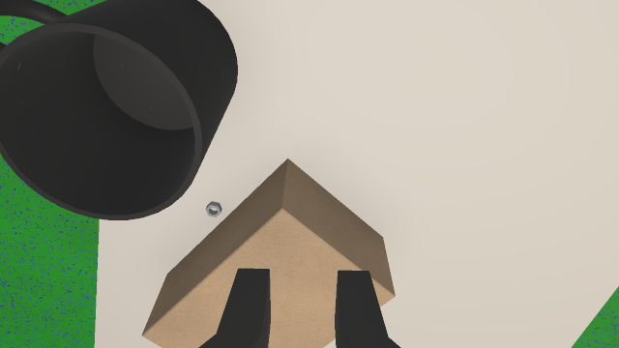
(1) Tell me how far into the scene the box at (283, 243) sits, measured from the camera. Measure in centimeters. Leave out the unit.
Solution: 26.8
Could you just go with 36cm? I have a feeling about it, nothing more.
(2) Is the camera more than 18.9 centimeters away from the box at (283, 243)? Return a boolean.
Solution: True
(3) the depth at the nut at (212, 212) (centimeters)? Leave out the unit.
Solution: 33.1
